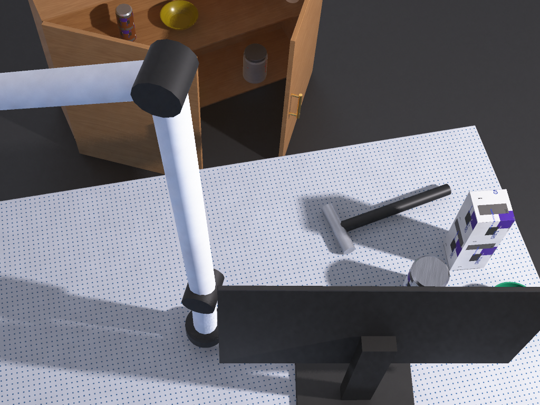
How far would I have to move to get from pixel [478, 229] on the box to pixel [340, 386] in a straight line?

39 cm

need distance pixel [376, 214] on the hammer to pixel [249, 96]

133 cm

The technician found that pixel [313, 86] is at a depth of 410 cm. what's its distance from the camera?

410 cm

